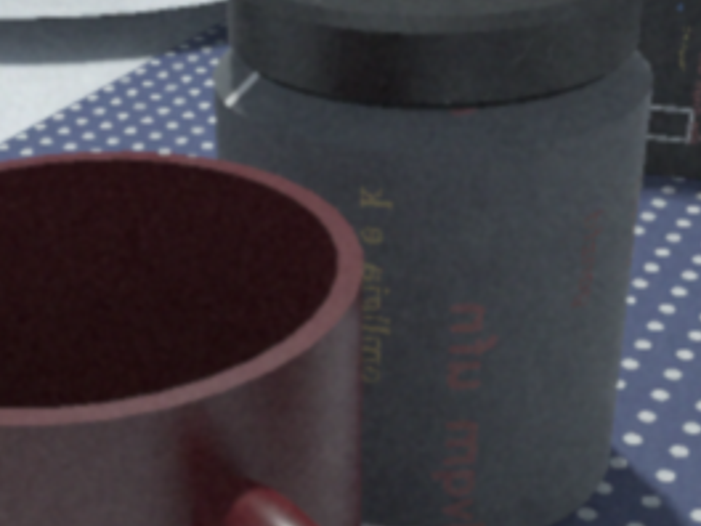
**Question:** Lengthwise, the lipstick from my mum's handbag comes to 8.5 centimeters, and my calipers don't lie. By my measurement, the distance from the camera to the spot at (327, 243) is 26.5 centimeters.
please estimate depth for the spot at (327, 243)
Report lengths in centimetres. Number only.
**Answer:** 26.5

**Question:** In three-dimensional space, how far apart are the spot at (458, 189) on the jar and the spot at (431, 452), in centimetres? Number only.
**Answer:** 6.9

